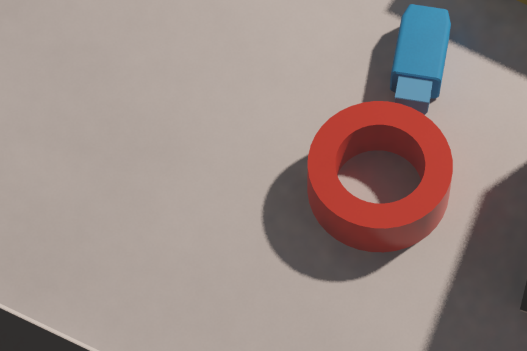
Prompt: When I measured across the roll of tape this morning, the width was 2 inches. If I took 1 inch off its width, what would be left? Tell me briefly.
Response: Going by the figure you gave, it's 1 inch.

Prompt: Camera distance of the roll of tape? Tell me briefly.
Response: That's 29 inches.

